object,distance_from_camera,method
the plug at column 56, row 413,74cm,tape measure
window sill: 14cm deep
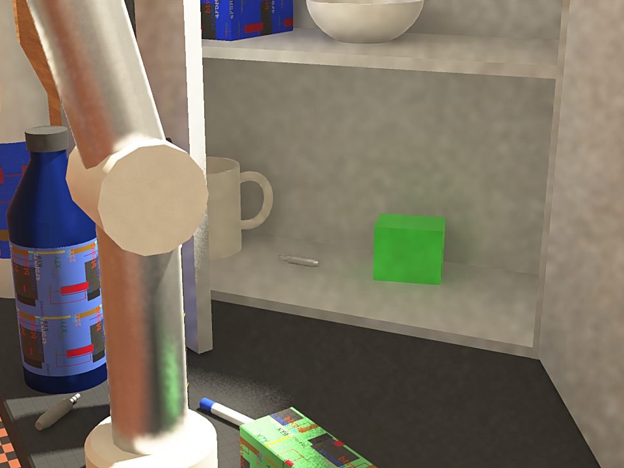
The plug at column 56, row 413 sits 74cm from the camera.
